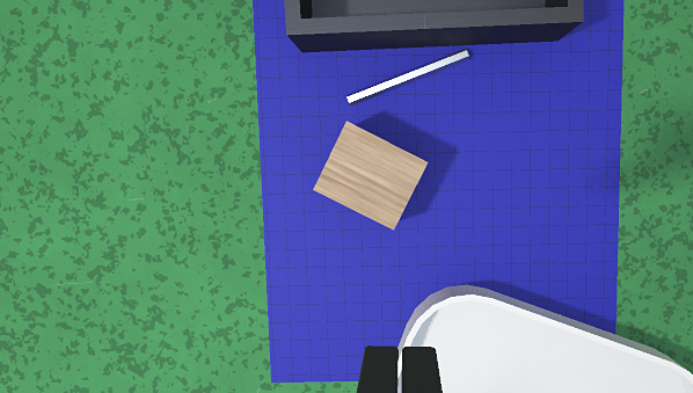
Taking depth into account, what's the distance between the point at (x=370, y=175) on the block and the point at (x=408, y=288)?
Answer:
Close to 8.4 cm.
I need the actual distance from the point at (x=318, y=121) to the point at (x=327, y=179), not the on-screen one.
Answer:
Approximately 5.2 cm.
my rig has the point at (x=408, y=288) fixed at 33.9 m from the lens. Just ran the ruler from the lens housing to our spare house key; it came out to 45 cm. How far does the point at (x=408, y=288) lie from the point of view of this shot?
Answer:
About 33.9 cm, going by the photo. Is 33.9 m a typo?
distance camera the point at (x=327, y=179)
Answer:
30 cm from the camera.
